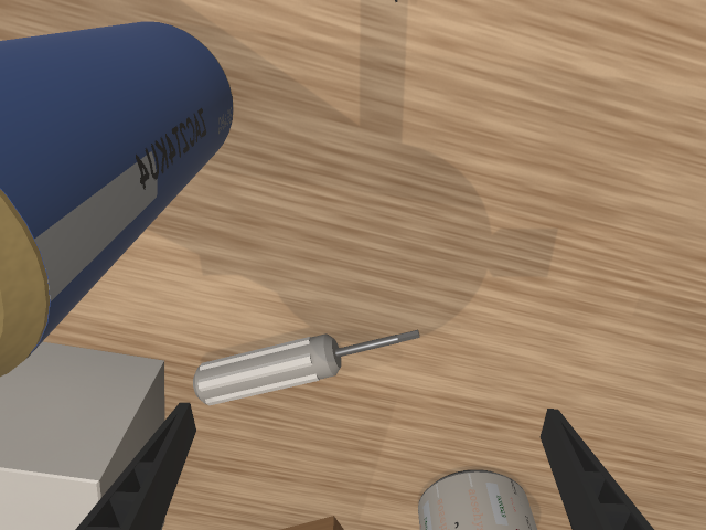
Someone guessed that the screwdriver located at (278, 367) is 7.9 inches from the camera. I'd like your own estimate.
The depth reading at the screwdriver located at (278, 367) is 8.9 inches.
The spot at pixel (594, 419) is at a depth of 10.5 inches.
